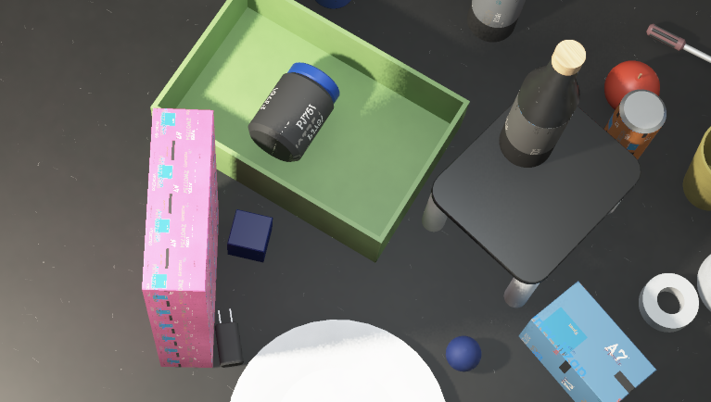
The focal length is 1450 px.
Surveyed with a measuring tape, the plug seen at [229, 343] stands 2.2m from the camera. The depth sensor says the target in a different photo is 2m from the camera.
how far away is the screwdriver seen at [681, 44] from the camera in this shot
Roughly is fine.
Roughly 2.4m.

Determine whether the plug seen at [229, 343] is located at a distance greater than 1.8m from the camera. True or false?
True.

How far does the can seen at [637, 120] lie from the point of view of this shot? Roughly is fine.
Roughly 2.2m.

